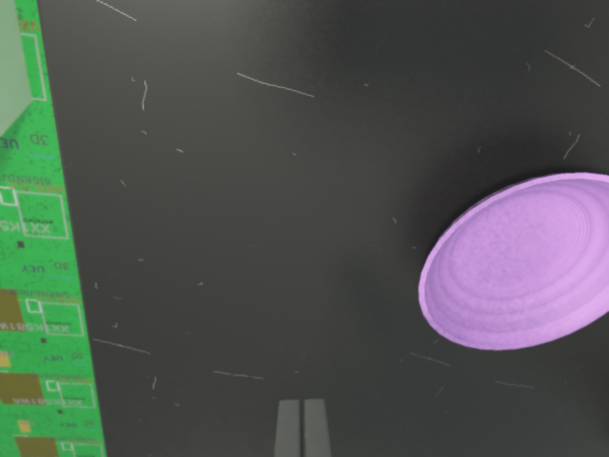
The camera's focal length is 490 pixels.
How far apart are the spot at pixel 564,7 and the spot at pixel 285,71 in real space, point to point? Approx. 11.8 centimeters
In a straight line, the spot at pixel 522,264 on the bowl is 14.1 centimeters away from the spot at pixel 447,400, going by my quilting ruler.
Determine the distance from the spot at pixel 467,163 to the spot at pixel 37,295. Approx. 113.2 centimeters
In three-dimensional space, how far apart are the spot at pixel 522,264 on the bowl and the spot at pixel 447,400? 14.1 centimeters
